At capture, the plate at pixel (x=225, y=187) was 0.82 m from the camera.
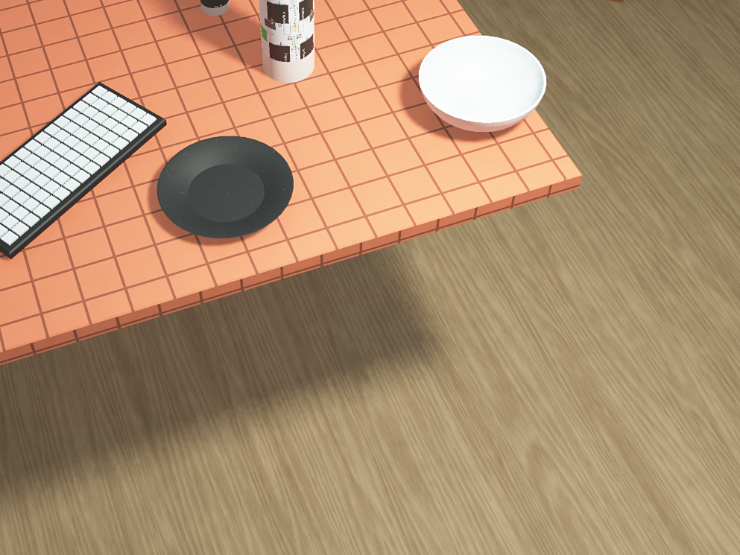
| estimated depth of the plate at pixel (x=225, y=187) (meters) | 0.82 |
